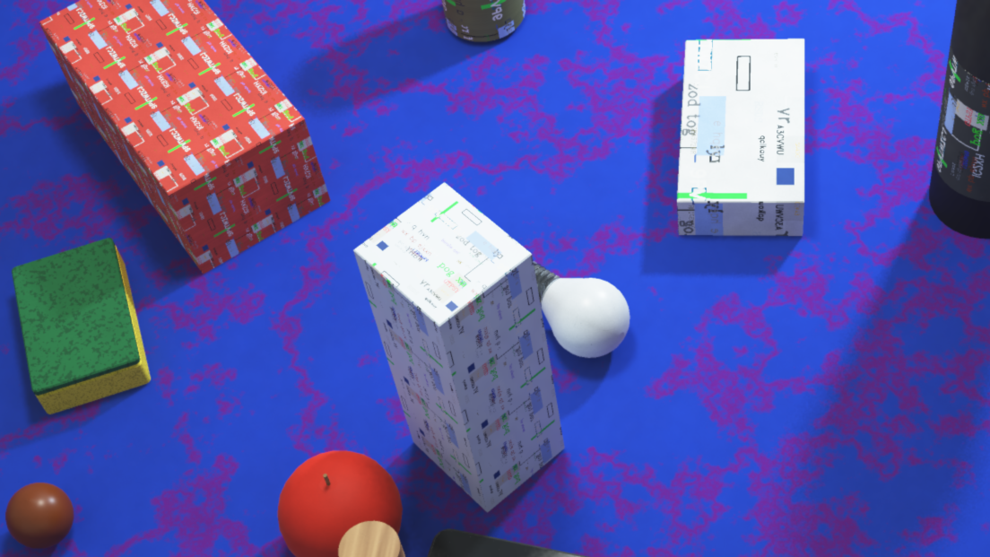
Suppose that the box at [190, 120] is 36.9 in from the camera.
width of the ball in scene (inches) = 1.3
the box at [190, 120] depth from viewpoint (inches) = 36.9
